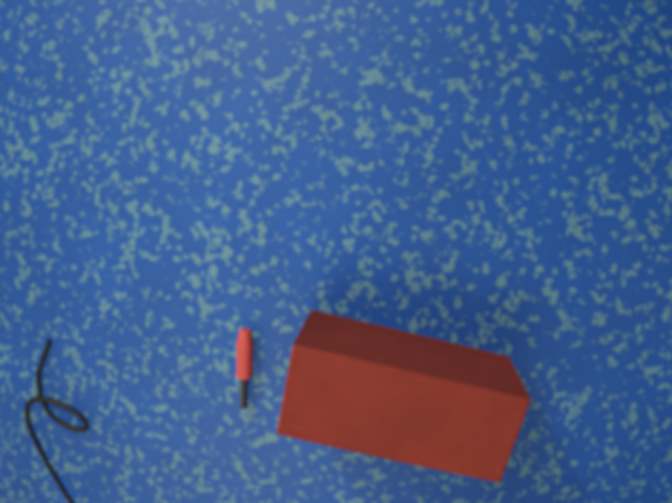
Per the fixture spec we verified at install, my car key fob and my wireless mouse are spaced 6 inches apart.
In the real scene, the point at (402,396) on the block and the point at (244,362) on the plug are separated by 3.6 inches, point to point.
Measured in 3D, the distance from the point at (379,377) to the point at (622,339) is 5.3 inches.
